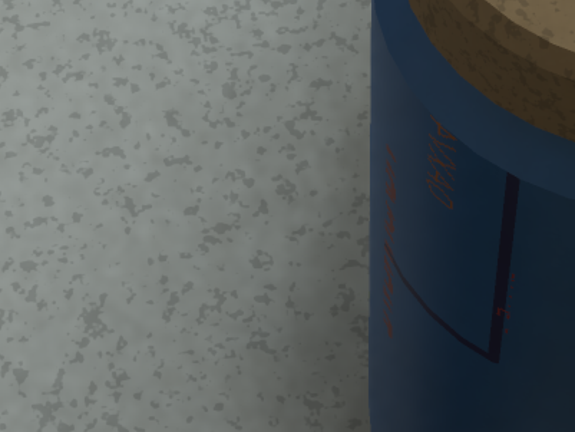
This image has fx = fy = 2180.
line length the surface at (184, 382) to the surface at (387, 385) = 5.4 centimeters
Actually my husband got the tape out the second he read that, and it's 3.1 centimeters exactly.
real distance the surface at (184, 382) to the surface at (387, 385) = 3.1 centimeters
